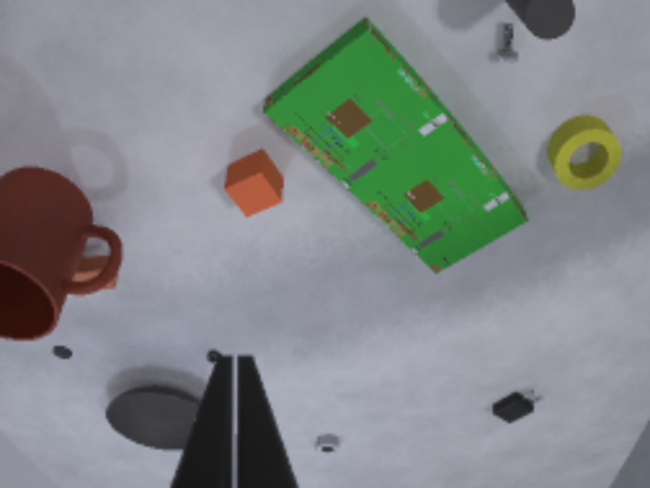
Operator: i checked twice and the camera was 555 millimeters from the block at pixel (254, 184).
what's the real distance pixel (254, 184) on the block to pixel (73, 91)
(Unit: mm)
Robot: 195
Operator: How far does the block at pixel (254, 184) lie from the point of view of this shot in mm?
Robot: 555
